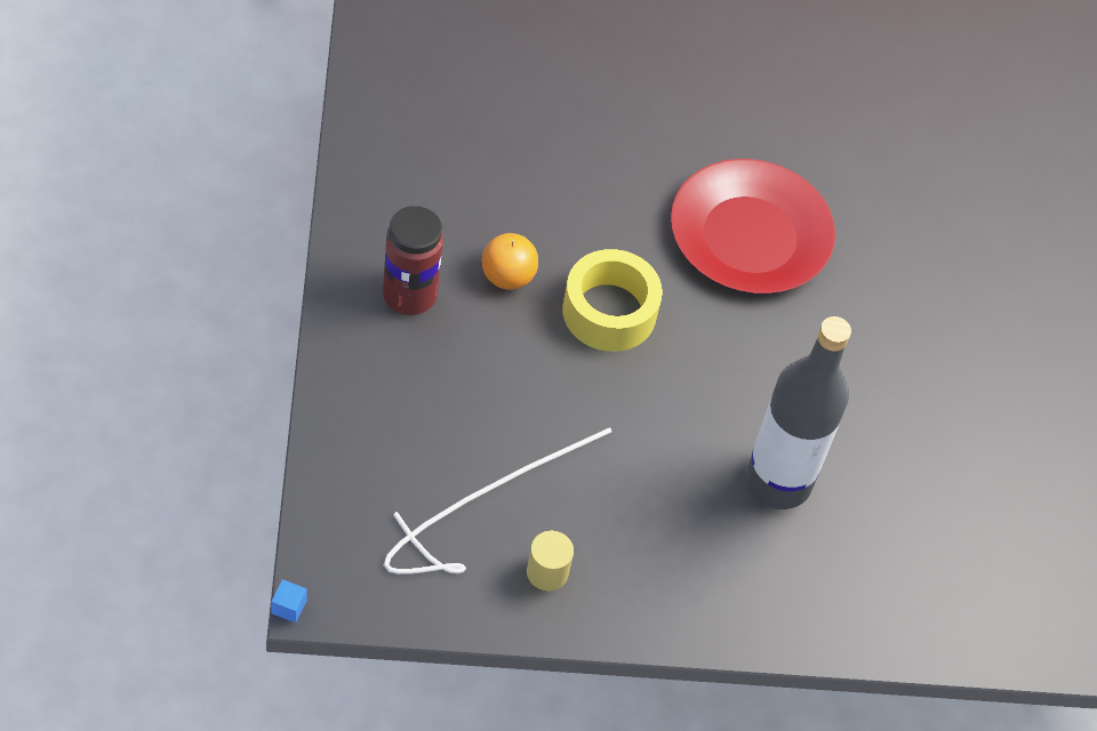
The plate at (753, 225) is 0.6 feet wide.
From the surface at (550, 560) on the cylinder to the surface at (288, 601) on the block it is 0.8 feet.
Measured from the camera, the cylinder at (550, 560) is 7.2 feet away.
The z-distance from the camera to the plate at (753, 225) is 8.2 feet.
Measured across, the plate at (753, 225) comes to 0.6 feet.
